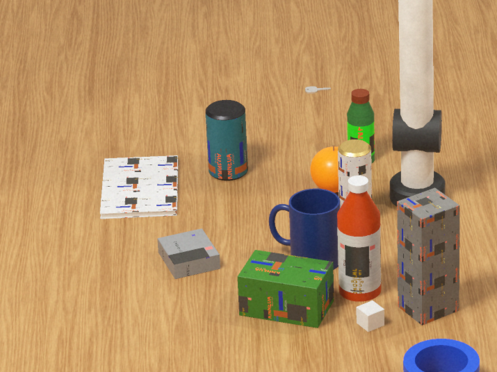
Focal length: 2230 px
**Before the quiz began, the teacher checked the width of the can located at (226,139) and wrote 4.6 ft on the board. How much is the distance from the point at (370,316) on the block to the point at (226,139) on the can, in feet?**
1.7 ft

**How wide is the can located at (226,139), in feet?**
4.6 ft can't be right. It looks like about 0.2 ft.

